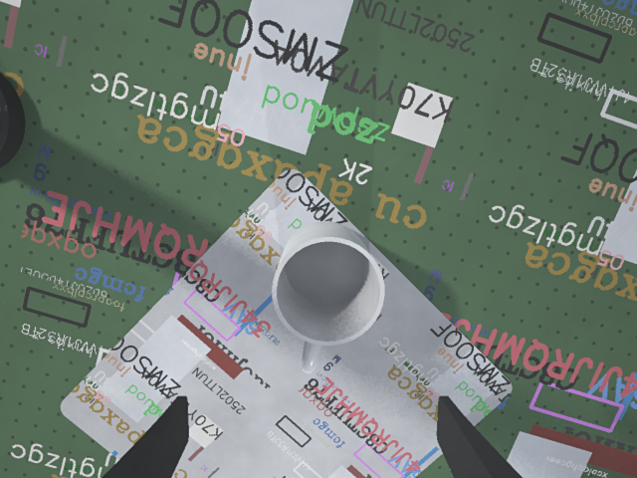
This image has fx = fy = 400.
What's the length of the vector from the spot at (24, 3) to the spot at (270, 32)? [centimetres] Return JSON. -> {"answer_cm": 18.9}
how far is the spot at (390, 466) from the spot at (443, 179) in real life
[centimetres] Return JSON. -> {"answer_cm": 27}
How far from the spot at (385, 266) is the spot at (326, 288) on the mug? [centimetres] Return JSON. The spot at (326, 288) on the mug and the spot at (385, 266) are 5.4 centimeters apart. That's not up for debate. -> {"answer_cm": 5.4}
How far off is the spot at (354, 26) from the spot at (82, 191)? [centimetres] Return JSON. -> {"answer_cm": 25.8}
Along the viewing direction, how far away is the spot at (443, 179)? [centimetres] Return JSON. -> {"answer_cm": 33.3}
